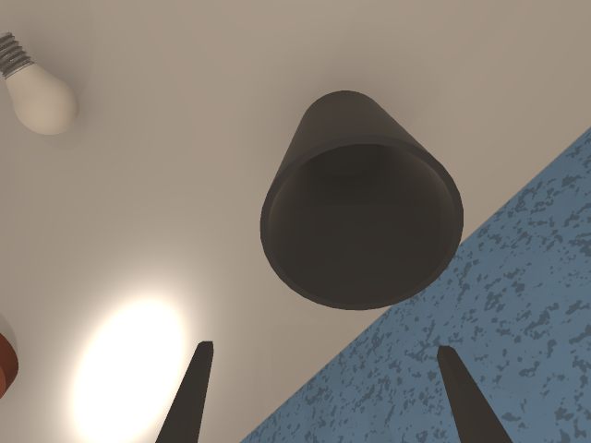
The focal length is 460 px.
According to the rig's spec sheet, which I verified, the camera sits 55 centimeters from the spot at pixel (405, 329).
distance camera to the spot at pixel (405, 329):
55 centimeters
